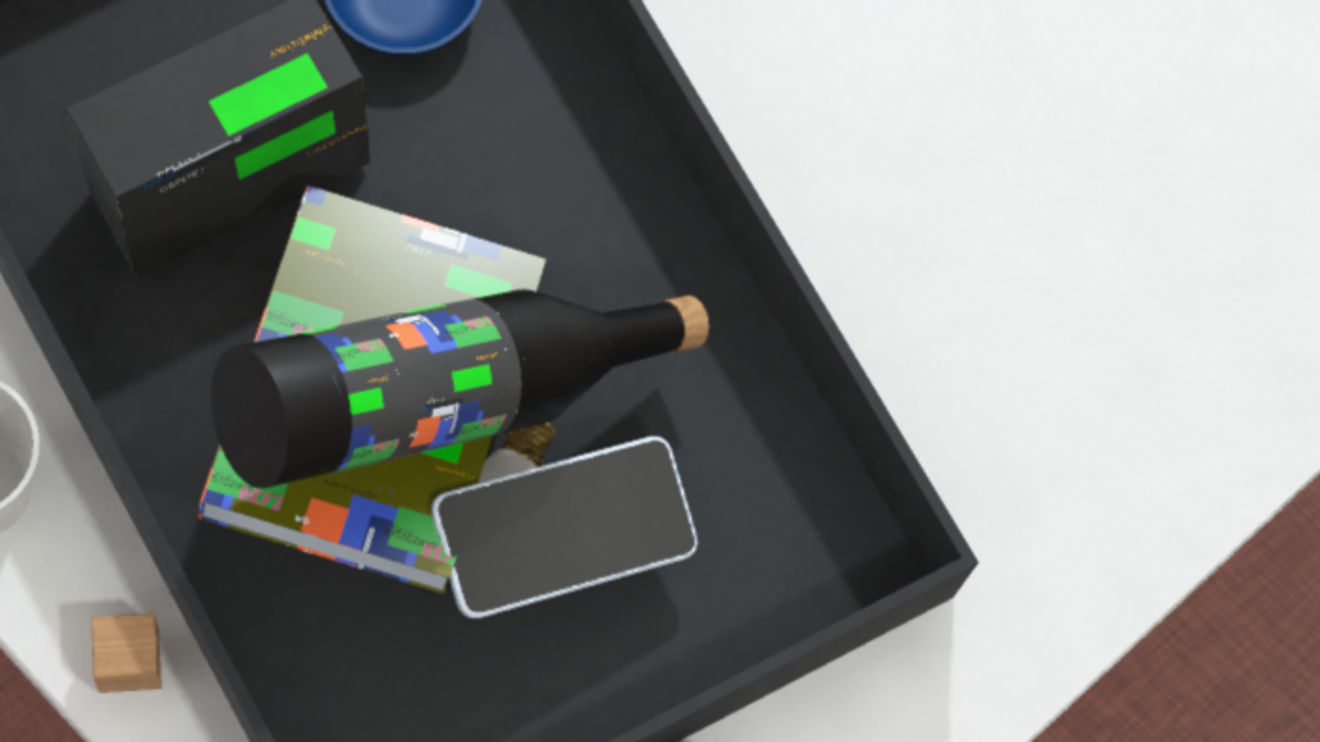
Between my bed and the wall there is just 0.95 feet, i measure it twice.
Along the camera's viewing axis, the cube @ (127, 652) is 5.5 feet out.
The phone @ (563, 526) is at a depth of 5.5 feet.
